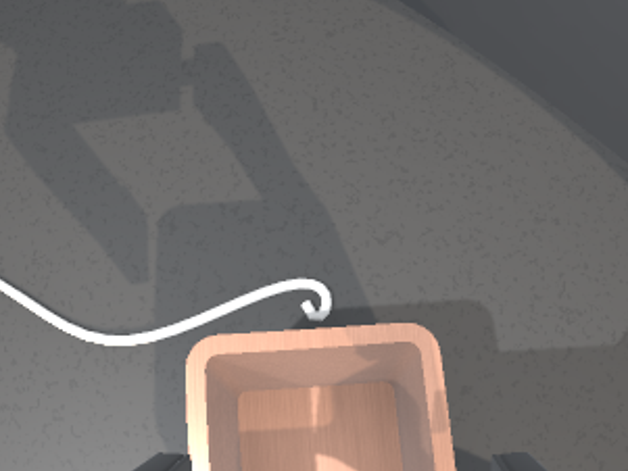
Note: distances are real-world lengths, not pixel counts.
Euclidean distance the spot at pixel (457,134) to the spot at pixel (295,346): 0.169 m
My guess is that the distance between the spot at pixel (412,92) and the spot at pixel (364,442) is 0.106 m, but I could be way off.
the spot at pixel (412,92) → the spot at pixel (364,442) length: 0.183 m
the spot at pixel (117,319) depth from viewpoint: 0.256 m
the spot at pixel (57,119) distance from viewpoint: 0.303 m
